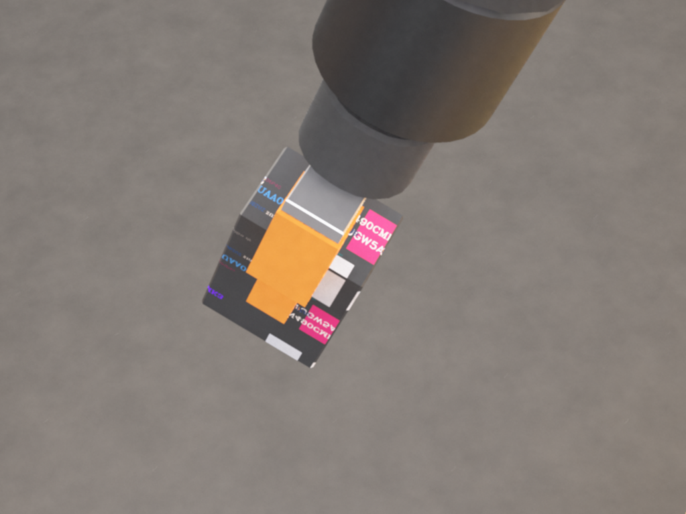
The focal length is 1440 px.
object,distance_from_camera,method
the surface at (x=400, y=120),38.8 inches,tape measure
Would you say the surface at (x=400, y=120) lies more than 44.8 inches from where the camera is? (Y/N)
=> N
